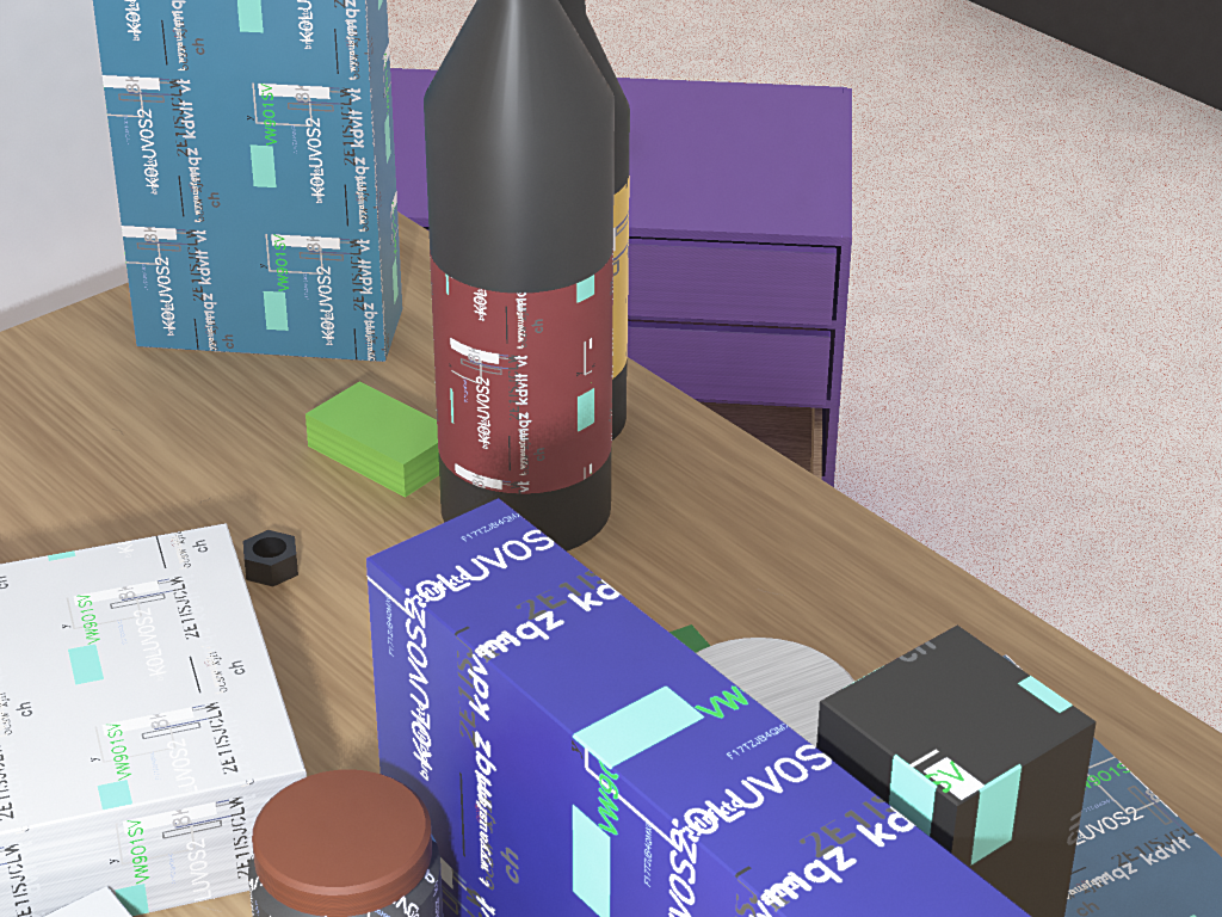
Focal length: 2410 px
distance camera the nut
118.5 cm.

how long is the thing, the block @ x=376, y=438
7.5 cm.

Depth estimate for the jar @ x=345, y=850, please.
87.5 cm.

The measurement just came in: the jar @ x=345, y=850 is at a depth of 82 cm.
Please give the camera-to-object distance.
82 cm.

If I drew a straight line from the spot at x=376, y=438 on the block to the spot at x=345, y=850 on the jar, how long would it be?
38.6 cm.

